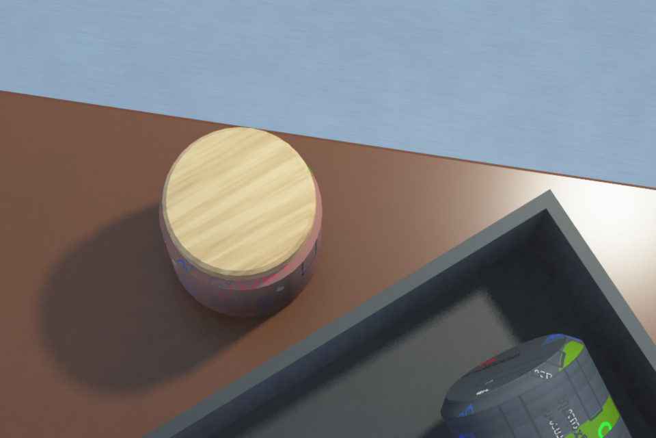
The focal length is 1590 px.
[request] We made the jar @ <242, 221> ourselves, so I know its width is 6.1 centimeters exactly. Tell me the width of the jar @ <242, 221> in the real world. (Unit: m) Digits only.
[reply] 0.061
